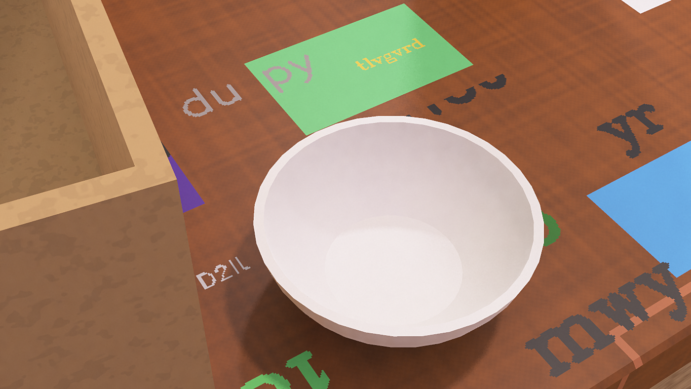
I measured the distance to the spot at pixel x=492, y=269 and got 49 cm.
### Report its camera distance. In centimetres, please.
49

